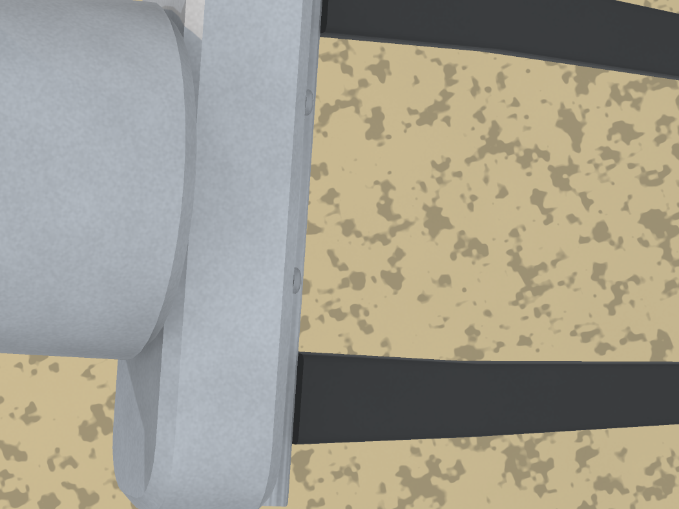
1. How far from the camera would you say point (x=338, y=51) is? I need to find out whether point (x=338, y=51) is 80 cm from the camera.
86.8 cm
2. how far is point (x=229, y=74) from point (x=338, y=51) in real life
31.2 cm
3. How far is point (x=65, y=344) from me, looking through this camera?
55.5 cm
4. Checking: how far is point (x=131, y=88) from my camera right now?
54.1 cm
